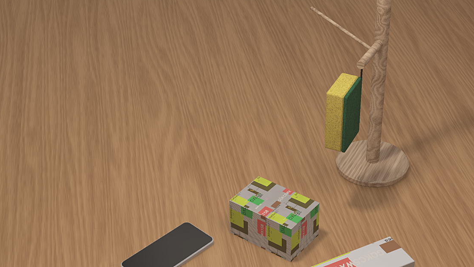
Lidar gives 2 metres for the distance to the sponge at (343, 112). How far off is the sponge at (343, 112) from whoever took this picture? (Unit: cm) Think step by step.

Distance from the camera = 200.0 cm (given)
So the depth is 200.0 cm.
